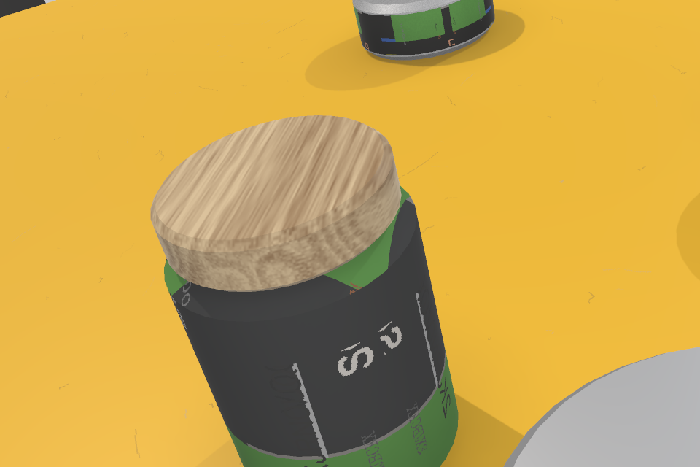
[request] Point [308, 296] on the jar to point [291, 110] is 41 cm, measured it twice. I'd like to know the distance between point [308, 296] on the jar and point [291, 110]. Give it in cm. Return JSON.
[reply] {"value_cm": 41}
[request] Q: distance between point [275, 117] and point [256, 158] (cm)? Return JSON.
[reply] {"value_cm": 36}
